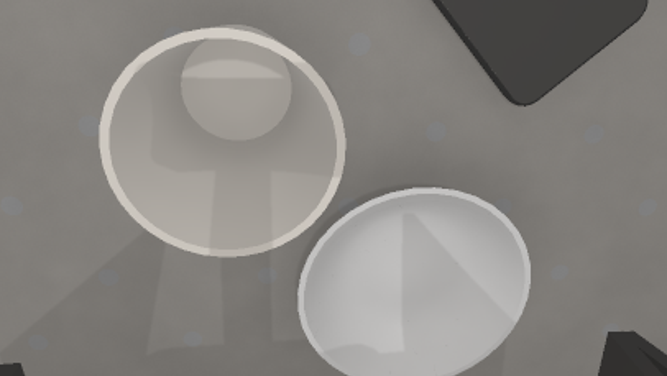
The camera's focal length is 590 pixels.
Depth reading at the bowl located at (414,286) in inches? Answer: 12.6
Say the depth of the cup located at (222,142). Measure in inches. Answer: 10.7
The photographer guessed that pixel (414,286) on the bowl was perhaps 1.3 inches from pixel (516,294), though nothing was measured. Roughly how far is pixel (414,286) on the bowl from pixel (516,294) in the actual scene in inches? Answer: 2.1
